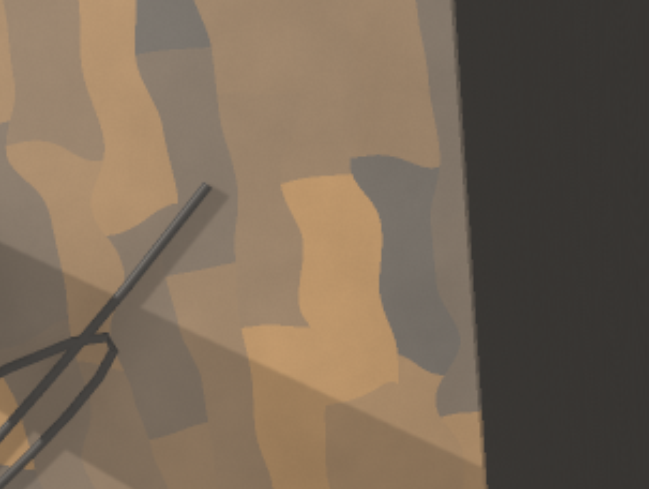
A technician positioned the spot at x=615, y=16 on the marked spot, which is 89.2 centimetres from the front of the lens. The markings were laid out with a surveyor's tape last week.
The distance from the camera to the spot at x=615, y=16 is 89.2 centimetres.
